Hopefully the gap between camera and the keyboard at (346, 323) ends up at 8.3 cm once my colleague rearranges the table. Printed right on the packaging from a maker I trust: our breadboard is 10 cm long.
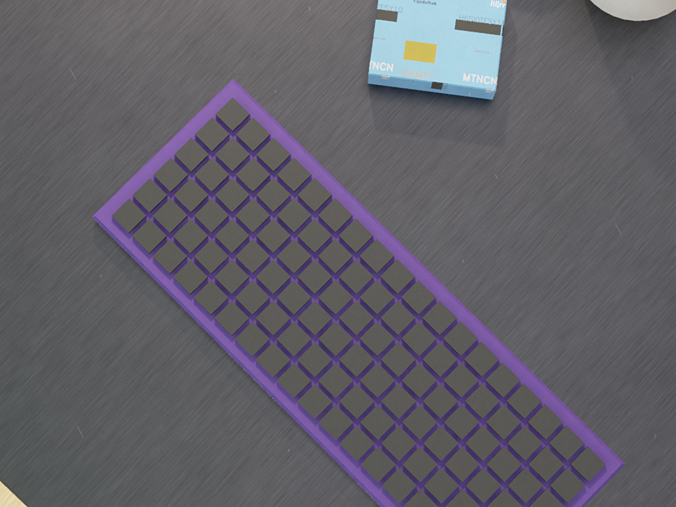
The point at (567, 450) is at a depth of 109.9 cm.
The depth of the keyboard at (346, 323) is 110.9 cm.
